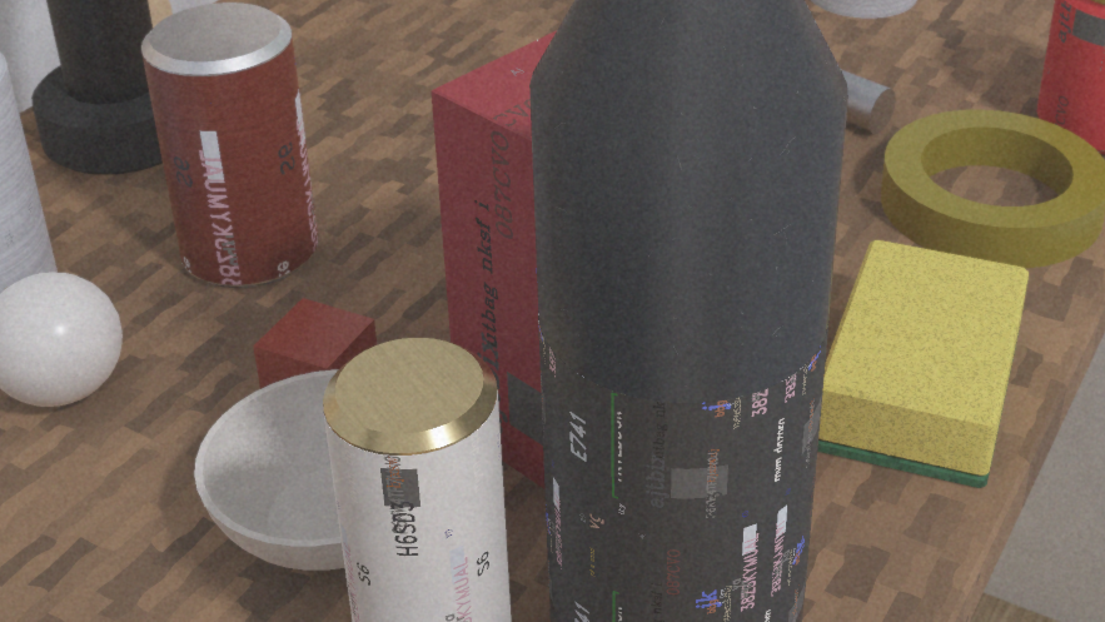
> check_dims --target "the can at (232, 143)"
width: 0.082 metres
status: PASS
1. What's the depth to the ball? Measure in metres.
The depth is 0.804 metres.
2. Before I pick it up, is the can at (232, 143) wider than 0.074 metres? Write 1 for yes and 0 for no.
1
